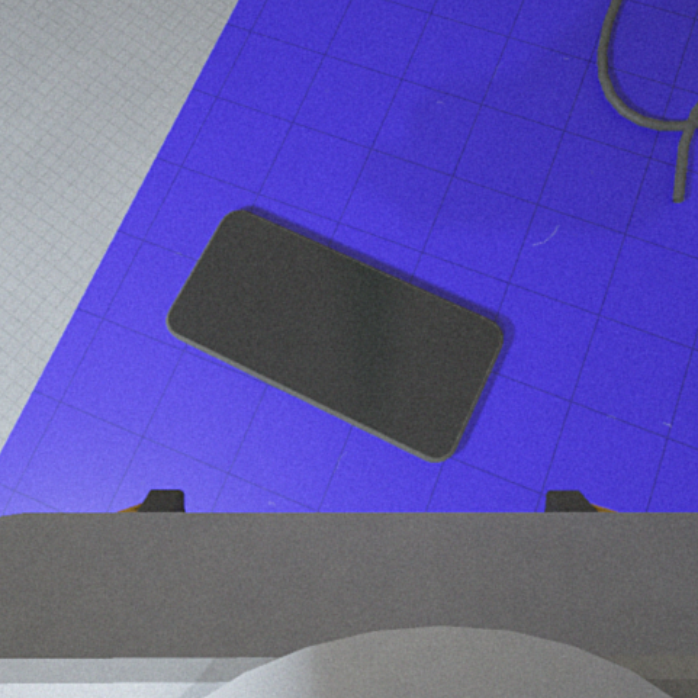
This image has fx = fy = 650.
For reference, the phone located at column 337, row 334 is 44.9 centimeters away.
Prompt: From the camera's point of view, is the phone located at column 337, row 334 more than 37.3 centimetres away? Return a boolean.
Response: true

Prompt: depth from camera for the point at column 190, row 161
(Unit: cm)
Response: The camera is 49.8 centimetres from the point at column 190, row 161.

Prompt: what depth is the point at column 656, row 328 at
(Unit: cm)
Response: The camera is 45.4 centimetres from the point at column 656, row 328.

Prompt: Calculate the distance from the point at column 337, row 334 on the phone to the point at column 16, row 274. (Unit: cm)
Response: It comes to 24.6 centimetres.

